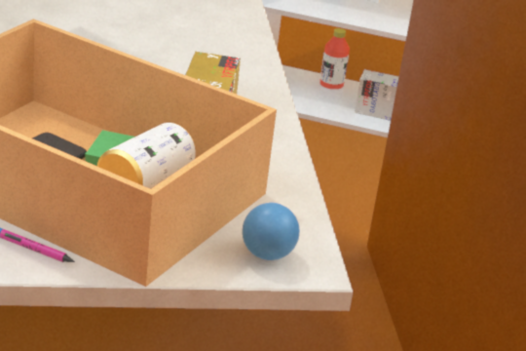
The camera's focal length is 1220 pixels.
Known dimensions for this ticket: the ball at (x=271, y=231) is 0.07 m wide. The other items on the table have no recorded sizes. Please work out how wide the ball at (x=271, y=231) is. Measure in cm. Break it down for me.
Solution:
Actual size ≈ 7.0 cm (from the question)
There's nothing to calculate: the width is 7.0 cm.
